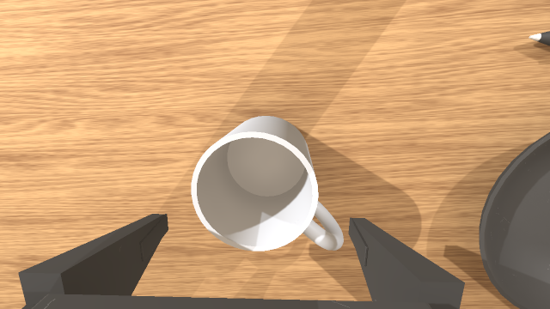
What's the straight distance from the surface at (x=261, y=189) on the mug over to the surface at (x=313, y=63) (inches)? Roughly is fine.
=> 4
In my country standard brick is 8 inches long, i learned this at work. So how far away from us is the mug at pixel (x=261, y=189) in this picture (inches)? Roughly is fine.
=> 9
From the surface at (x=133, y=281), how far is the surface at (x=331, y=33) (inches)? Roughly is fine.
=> 7
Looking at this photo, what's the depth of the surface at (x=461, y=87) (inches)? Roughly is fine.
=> 8
